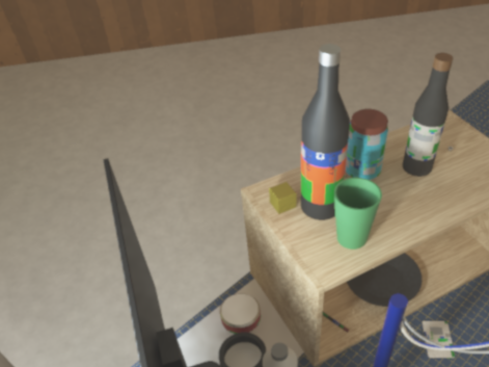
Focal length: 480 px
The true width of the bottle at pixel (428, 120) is 5.8 cm.
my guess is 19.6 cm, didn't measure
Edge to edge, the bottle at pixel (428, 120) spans 5.8 cm.
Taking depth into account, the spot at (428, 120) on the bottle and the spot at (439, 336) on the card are 44.5 cm apart.
